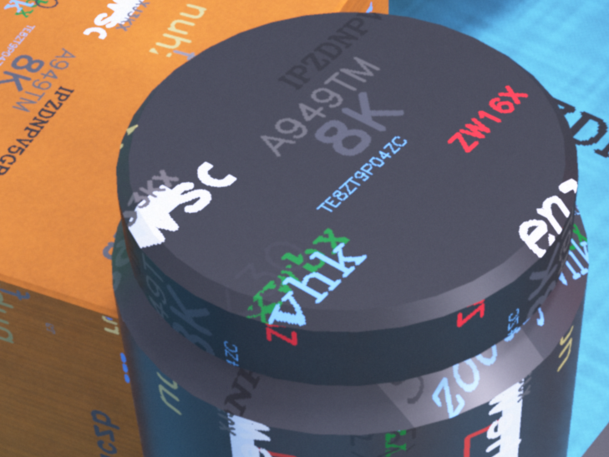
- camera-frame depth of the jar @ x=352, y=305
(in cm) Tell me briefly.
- 22.1 cm from the camera.
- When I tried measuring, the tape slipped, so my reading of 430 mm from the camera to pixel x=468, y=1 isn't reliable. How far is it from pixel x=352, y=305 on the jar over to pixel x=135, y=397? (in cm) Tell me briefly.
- ~5.4 cm
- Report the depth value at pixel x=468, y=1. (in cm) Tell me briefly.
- About 45 cm.
